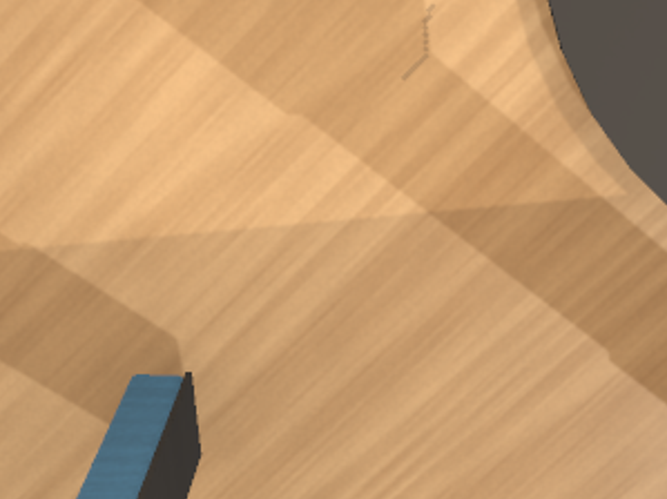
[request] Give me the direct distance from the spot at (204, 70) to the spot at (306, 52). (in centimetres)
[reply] That's roughly 1.4 cm.
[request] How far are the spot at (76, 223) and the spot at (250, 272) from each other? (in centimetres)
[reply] About 2.4 cm.
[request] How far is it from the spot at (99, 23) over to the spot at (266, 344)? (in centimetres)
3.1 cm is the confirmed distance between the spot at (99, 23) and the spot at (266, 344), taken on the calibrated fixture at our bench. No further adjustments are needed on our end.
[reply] From what you told me, 3.1 cm.
